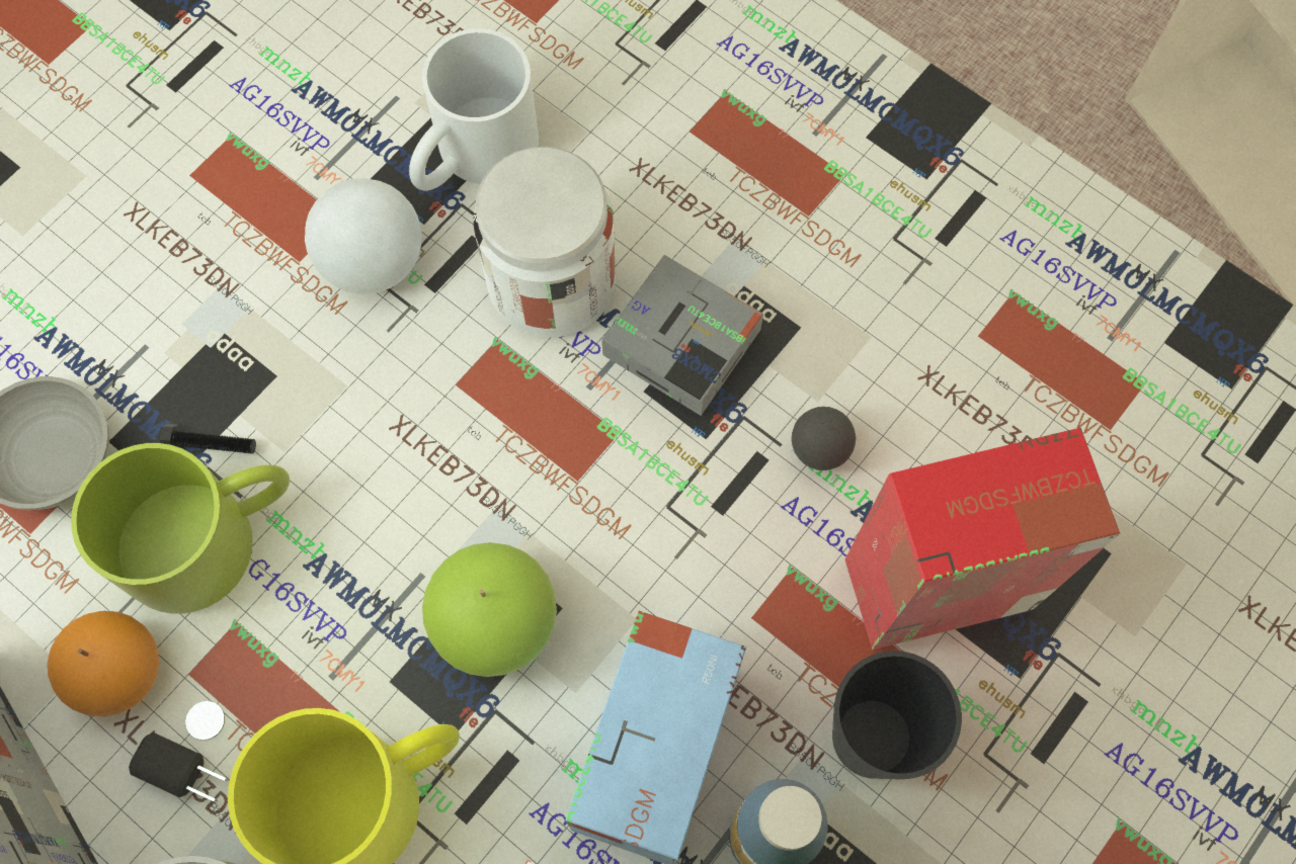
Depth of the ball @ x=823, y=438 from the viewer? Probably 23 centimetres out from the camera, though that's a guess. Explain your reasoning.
Real size ~ 3.8 cm
Edges: (792, 438), (855, 438)
Size in pixels = 855 - 792 = 63 px
Focal length ~ 1470 px
Distance = focal length * real size / size in pixels = 1470 * 3.8 / 63 = 88.7 cm
